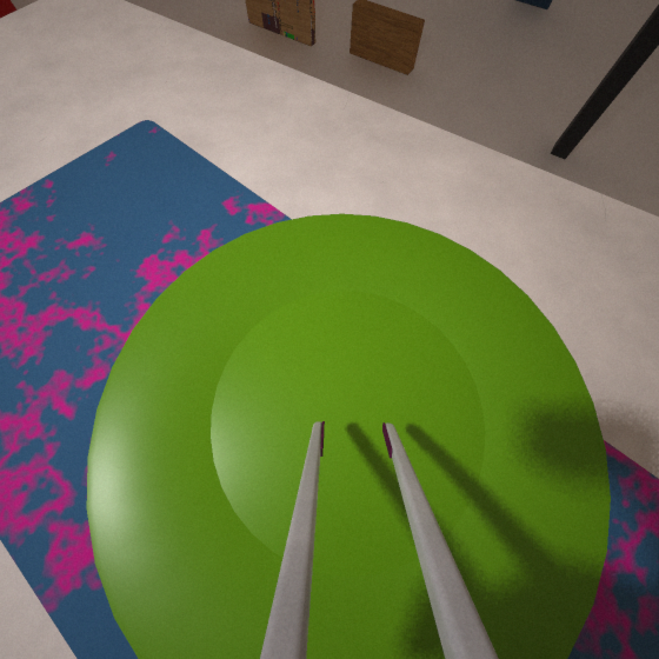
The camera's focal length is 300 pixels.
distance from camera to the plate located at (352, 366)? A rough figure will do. 0.18 m
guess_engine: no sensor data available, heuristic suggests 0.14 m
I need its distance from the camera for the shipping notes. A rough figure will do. 0.18 m
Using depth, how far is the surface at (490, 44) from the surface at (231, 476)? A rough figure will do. 2.92 m
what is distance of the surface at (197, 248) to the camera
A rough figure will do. 0.22 m
